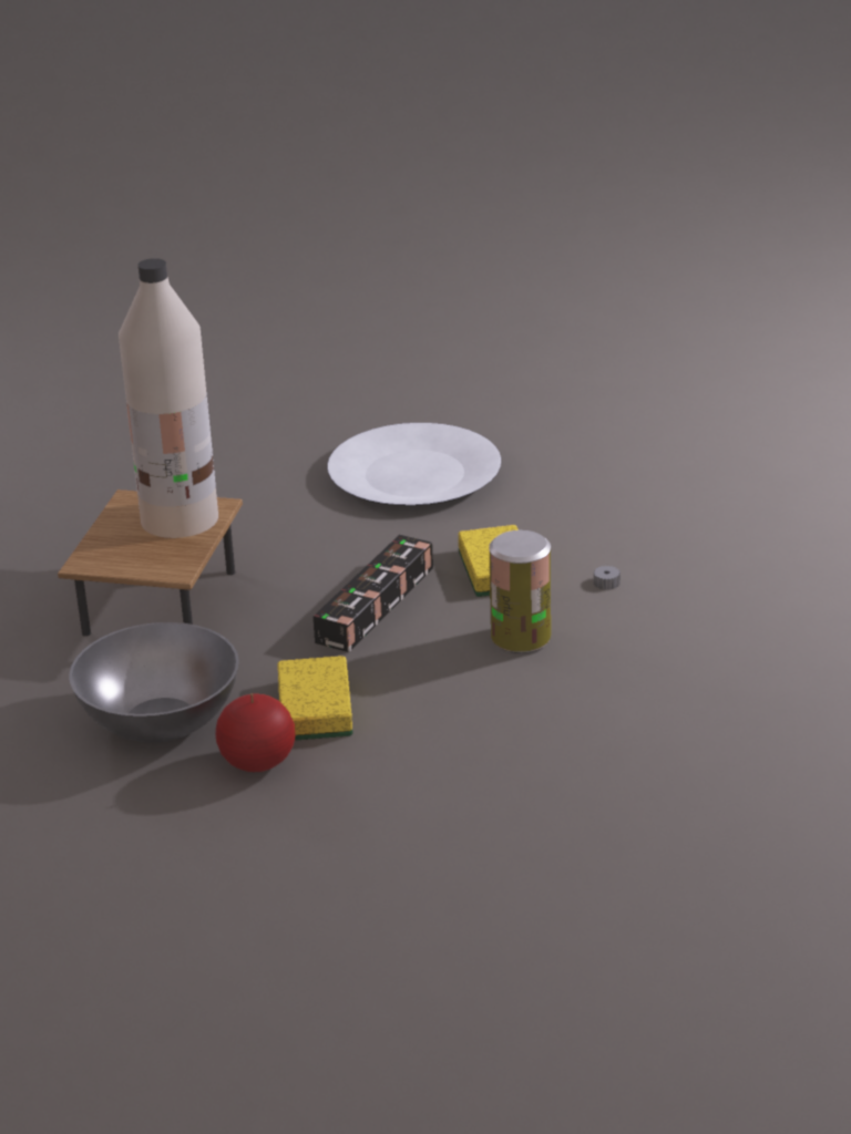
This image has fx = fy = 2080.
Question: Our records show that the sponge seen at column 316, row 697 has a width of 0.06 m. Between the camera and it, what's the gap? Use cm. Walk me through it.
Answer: Physical span ~ 6.0 cm (from the question)
Edges: (280, 701), (349, 695)
Span in pixels = sqrt((349 - 280)**2 + (701 - 695)**2) = 69 px
Distance from the camera = focal length * physical span / span in pixels = 2080 * 6.0 / 69 = 180.9 cm
